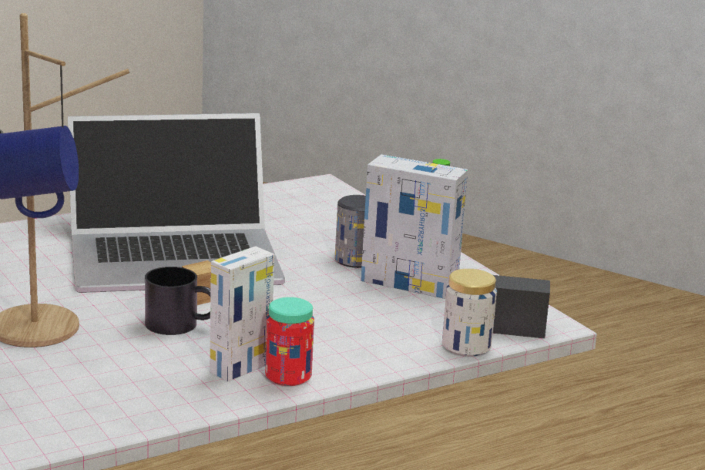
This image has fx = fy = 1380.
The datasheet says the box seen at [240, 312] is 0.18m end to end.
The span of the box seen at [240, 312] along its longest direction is 0.18m.
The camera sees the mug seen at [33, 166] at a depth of 1.83m.
